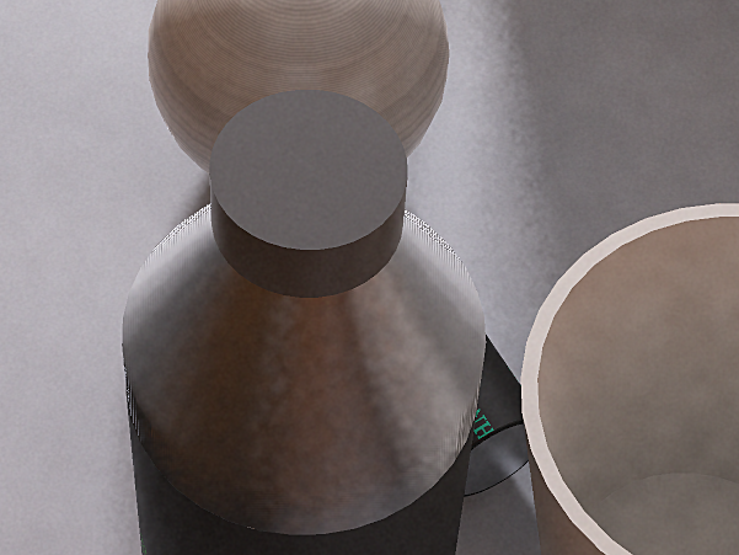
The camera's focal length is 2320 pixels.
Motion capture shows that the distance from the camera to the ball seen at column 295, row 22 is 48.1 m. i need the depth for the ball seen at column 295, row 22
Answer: I think there's been a mix-up: it looks like 48.1 centimetres, not 48.1 m.
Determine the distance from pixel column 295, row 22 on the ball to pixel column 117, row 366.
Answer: 8.6 centimetres.
